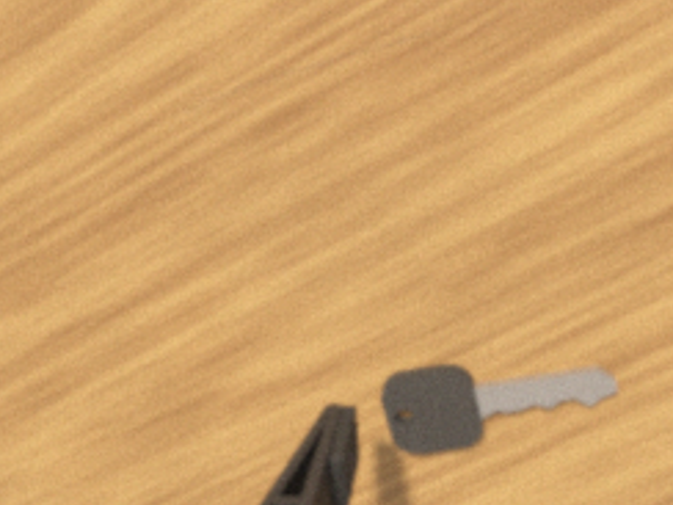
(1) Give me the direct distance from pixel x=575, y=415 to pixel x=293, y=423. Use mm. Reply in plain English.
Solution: Straight-line distance, pixel x=575, y=415 to pixel x=293, y=423: 58 millimeters.
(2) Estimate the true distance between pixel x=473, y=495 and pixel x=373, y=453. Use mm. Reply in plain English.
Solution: A string stretched from pixel x=473, y=495 to pixel x=373, y=453 would measure 23 millimeters.
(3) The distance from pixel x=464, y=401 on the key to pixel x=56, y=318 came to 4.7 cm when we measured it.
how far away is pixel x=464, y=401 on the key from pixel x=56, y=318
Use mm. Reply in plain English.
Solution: A string stretched from pixel x=464, y=401 on the key to pixel x=56, y=318 would measure 47 millimeters.
